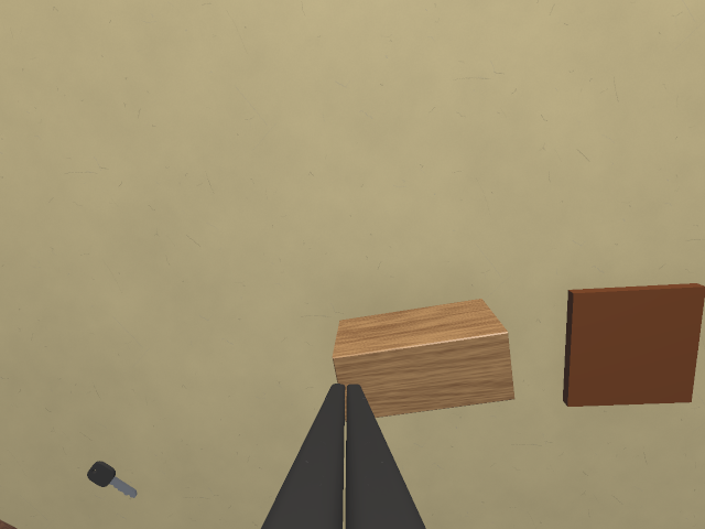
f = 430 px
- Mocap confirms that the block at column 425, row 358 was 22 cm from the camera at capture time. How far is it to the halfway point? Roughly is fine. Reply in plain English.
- It works out to 11 cm.
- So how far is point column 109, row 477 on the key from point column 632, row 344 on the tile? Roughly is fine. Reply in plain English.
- Going straight from point column 109, row 477 on the key to point column 632, row 344 on the tile covers 36 cm.
